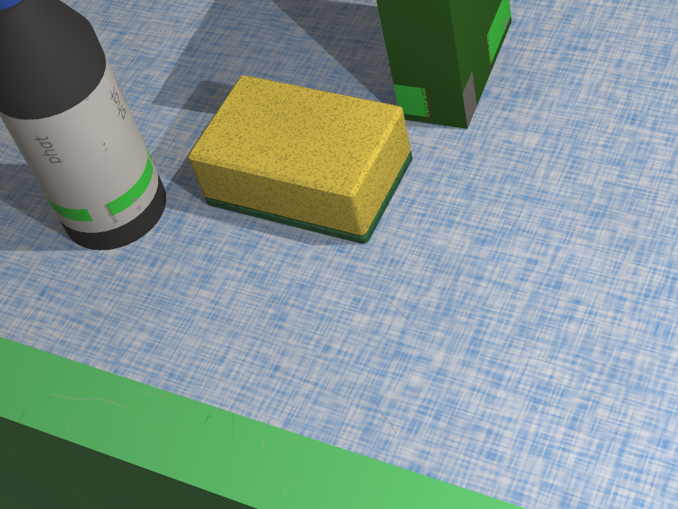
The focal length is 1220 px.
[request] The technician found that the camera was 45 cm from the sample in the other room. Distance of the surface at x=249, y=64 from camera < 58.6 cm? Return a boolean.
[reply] False
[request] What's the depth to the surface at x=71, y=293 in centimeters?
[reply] 63.3
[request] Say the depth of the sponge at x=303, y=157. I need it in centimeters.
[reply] 60.7
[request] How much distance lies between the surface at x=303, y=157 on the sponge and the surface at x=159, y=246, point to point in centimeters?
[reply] 9.5
